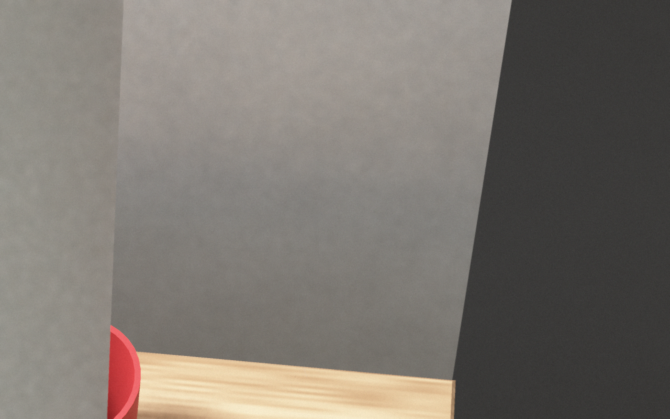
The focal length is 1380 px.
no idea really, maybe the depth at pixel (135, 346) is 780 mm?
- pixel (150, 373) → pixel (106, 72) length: 536 mm
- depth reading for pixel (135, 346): 1018 mm
